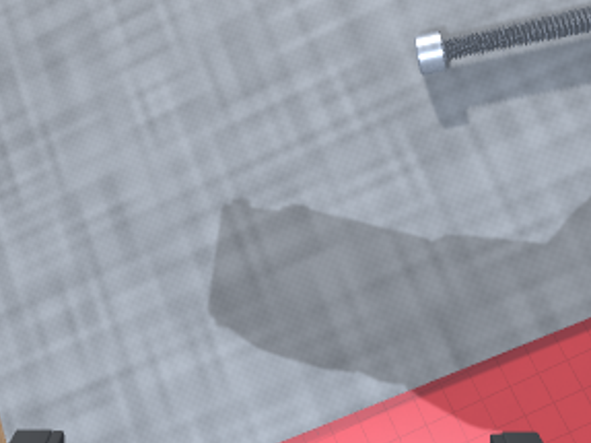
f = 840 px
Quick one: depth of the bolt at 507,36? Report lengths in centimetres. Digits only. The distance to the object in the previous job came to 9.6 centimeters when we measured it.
24.7
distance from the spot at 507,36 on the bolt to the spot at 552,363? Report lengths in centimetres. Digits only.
9.6
